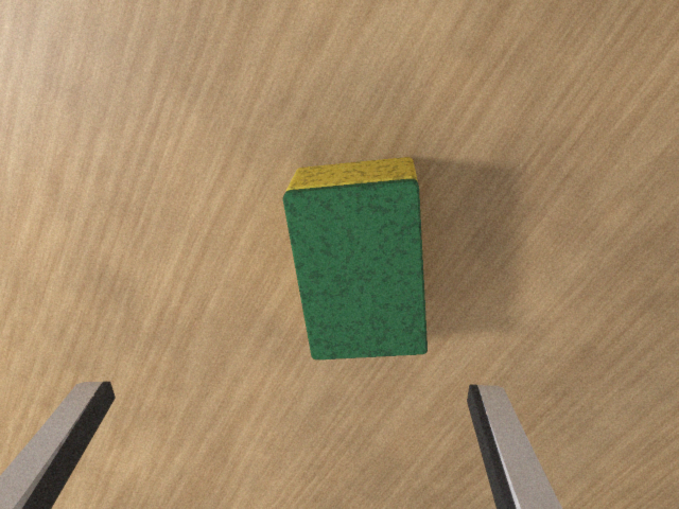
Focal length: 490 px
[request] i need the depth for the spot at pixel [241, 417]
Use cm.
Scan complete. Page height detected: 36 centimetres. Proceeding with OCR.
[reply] ~31.8 centimetres
